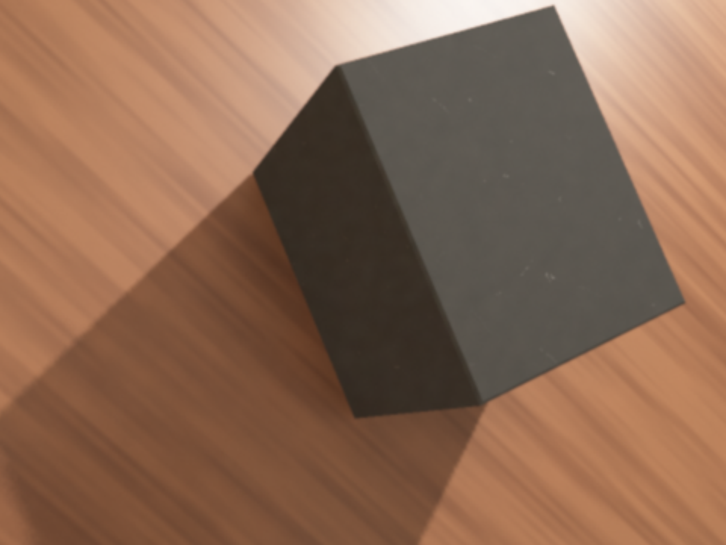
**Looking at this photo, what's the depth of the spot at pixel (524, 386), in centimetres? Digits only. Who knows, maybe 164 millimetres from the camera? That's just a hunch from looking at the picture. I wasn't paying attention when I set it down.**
29.1

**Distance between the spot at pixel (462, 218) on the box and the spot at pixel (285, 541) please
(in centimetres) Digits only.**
11.8

